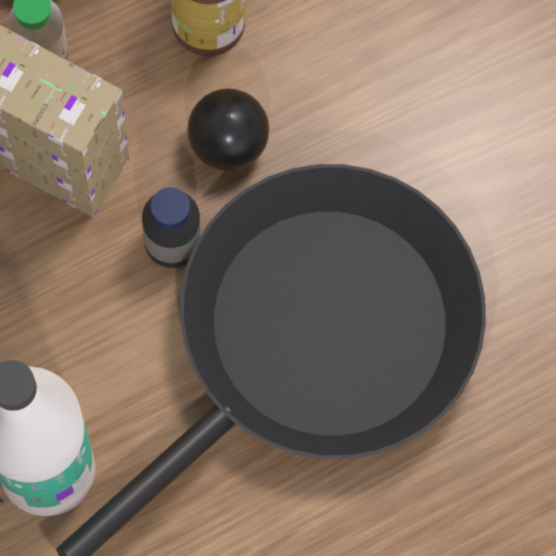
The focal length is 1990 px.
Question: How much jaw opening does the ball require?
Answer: My estimate is 0.07 m.

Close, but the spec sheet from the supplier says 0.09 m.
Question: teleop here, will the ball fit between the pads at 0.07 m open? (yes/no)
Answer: no

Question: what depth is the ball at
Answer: 2.17 m.

